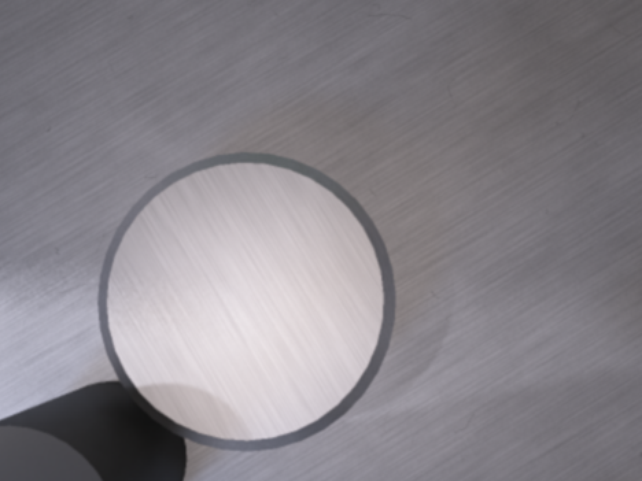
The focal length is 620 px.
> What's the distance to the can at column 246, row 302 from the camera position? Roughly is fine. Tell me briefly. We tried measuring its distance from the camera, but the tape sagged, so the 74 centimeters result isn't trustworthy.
Somewhere near 17 centimeters.
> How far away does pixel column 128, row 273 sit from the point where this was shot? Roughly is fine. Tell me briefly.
About 17 centimeters from the camera.
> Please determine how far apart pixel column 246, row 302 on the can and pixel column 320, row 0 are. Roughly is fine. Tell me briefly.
Just about 11 centimeters.
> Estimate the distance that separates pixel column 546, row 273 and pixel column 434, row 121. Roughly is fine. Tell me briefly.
Around 6 centimeters, point to point.
